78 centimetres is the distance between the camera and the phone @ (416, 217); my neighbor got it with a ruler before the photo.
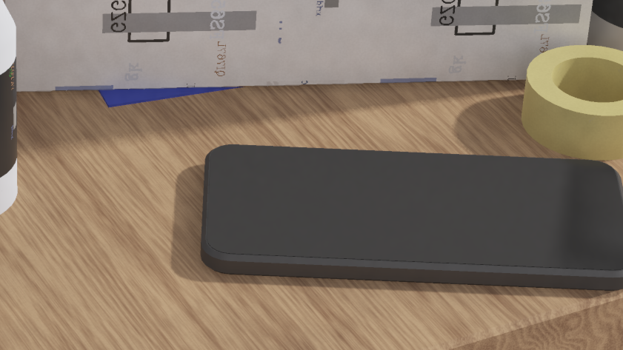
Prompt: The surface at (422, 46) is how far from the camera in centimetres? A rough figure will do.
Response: Approximately 86 centimetres.

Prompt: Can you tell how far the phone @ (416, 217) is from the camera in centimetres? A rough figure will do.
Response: 78 centimetres.

